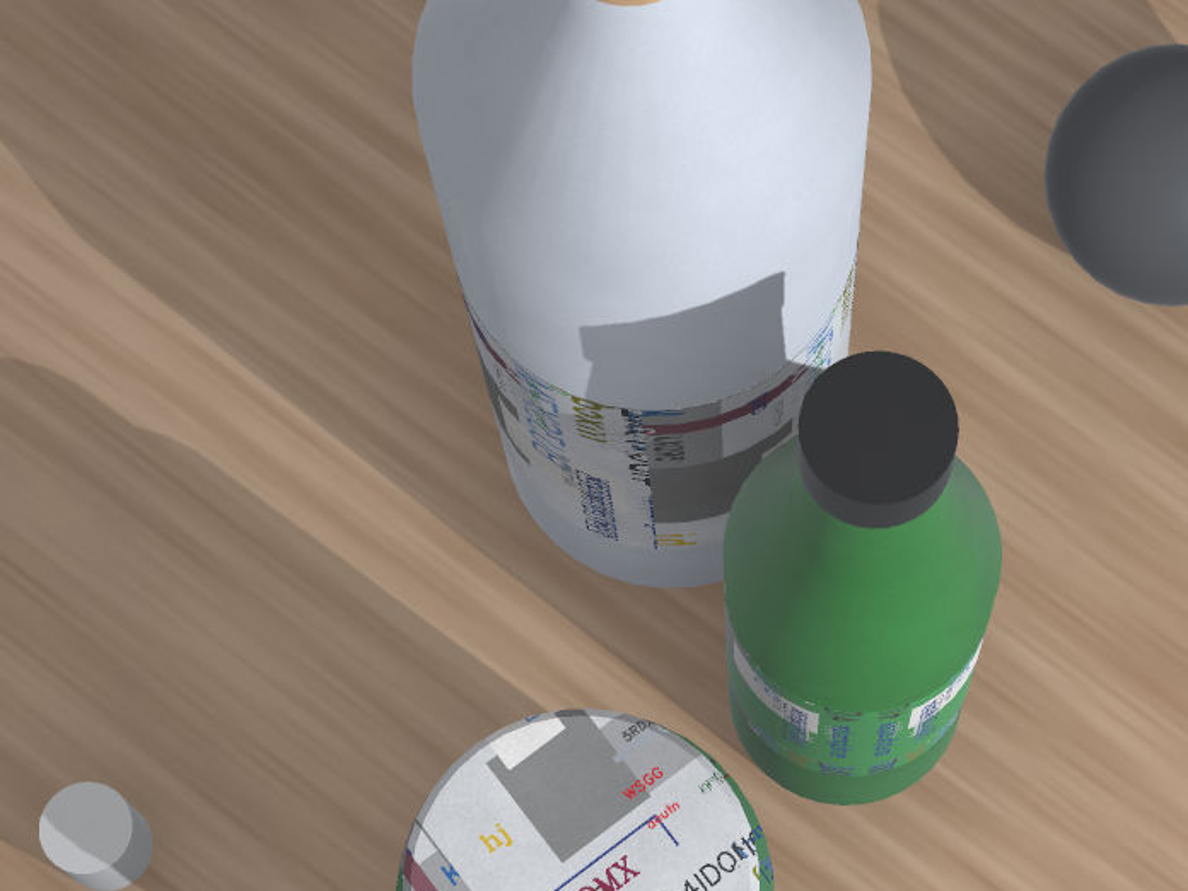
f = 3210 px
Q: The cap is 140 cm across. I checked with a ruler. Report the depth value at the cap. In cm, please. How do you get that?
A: 140 cm can't be right, so I'll go by the picture.
Actual size: about 3.0 cm
Edges: (51, 798), (139, 874)
Size in the image = sqrt((139 - 51)^2 + (874 - 798)^2) = 116 px
Distance = focal length * actual size / size in the image = 3210 * 3.0 / 116 = 83.0 cm
